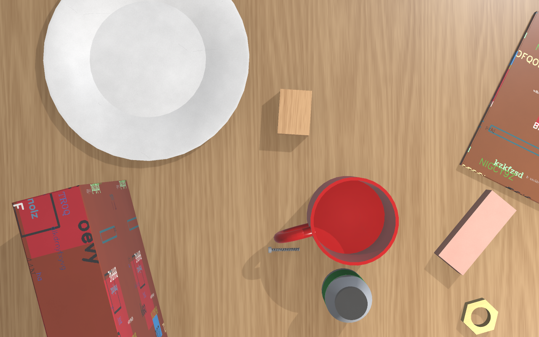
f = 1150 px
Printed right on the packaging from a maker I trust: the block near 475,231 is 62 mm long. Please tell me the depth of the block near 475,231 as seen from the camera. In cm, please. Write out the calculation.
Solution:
Actual size = 6.2 cm (your figure)
Opposite edges: (448, 264), (502, 198)
Size in pixels = √((502 - 448)² + (264 - 198)²) = 85 px
Distance from the camera = focal length × actual size / size in pixels = 1150 × 6.2 / 85 = 83.9 cm
